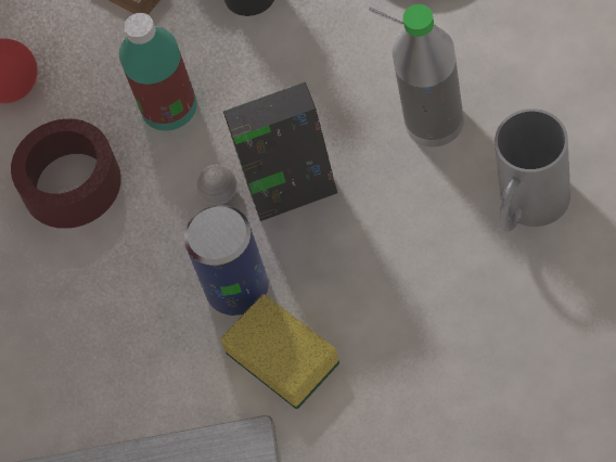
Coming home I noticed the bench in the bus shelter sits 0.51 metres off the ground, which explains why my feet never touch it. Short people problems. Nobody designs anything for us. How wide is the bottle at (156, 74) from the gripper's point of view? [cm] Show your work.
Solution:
Depth ≈ 204.5 cm
Edges: (128, 81), (182, 61)
Size in pixels = √((182 - 128)² + (81 - 61)²) = 58 px
Focal length ≈ 1950 px
True size = depth · size in pixels / focal length = 204.5 · 58 / 1950 = 6.1 cm
